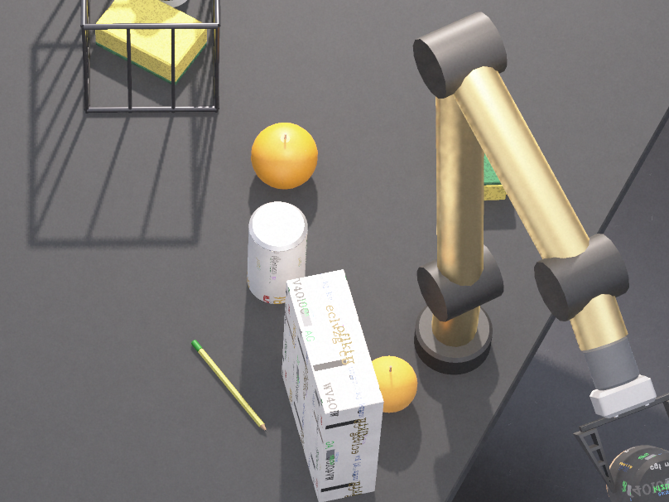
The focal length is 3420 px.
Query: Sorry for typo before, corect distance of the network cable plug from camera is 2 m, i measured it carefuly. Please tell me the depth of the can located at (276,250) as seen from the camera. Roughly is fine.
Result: Around 3.8 m
